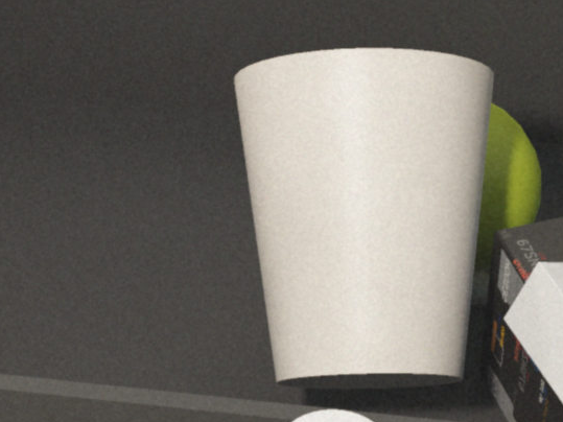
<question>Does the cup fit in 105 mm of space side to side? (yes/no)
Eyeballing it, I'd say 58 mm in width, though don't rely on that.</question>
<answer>yes</answer>
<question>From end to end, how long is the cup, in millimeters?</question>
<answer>~118 mm</answer>
